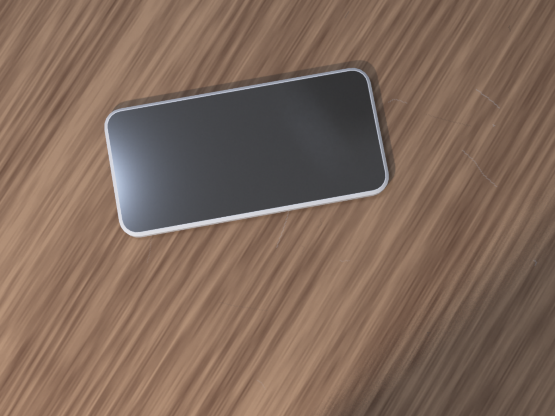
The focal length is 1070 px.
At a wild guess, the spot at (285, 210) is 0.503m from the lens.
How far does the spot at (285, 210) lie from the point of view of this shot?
0.578m.
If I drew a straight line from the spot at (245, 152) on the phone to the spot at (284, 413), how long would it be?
0.141m.
